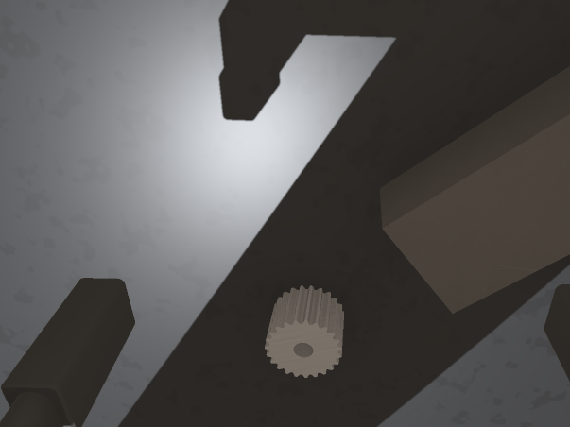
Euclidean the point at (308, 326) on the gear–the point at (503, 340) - 88 mm
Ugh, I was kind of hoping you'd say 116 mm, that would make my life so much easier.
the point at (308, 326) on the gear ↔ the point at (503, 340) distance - 88 mm
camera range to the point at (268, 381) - 237 mm
